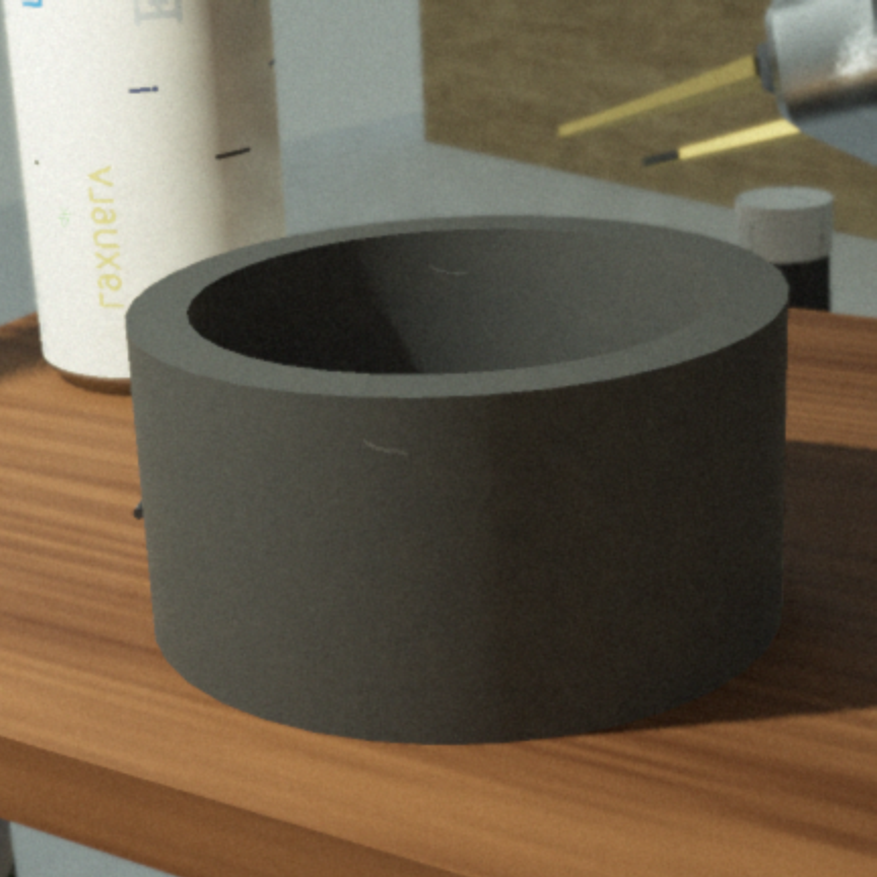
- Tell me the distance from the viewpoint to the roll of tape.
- 26 centimetres from the camera.
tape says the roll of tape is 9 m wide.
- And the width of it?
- About 9 centimetres, going by the photo. Is 9 m a typo?
